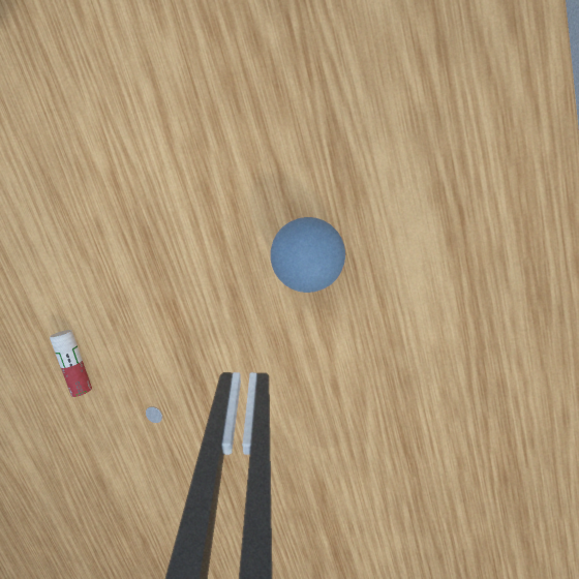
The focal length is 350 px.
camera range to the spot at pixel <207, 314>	338mm.
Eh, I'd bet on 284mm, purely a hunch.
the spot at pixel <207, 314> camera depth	338mm.
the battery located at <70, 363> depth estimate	374mm.
